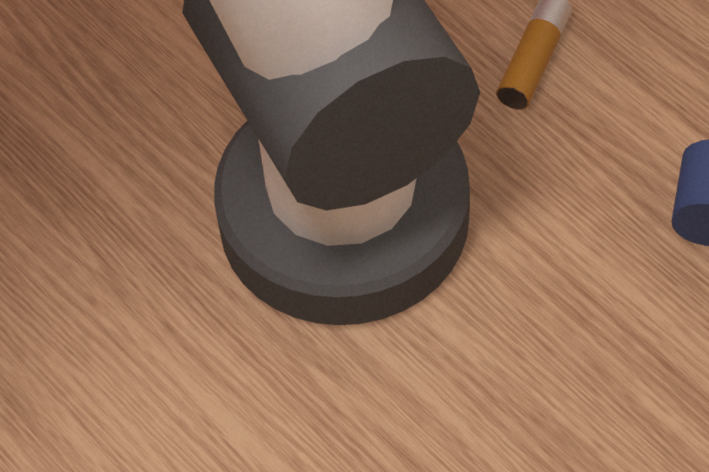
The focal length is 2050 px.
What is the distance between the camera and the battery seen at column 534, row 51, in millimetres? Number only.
1052
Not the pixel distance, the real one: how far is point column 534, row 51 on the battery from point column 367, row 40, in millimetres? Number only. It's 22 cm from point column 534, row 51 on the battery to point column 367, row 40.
220
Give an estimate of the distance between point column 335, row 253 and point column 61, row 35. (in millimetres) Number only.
221
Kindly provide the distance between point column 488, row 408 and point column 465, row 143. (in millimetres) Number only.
151
